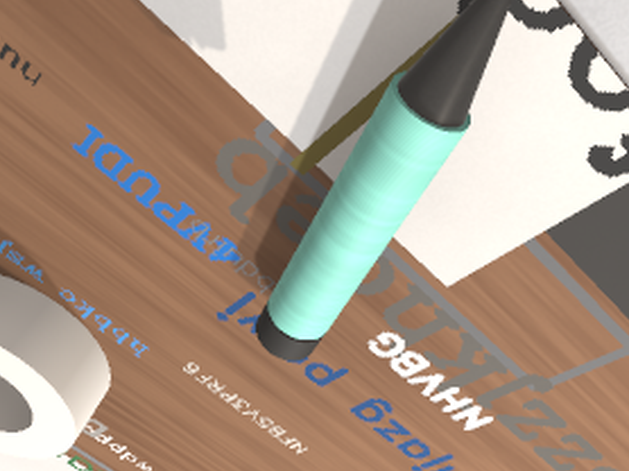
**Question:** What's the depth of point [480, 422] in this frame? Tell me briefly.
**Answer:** Somewhere near 6.7 inches.

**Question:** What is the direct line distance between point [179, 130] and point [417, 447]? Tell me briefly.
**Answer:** Just about 4.1 inches.

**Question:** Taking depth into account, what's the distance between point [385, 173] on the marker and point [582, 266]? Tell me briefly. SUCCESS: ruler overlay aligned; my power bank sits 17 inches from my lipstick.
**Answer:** roughly 1.9 inches

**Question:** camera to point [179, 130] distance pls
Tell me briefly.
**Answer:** The camera is 5.6 inches from point [179, 130].

